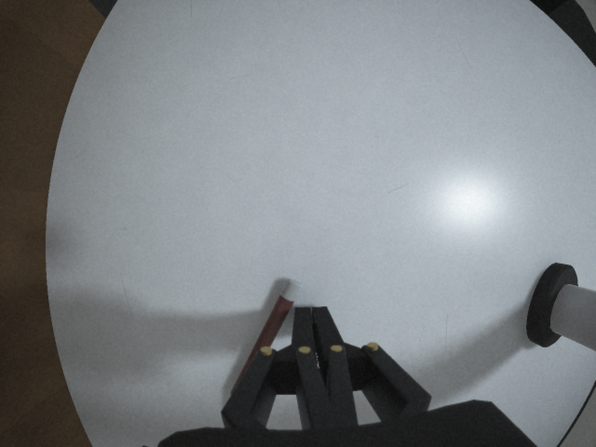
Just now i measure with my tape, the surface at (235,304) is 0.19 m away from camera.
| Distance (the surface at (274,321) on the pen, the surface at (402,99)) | 0.217 m |
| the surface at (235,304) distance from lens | 0.19 m |
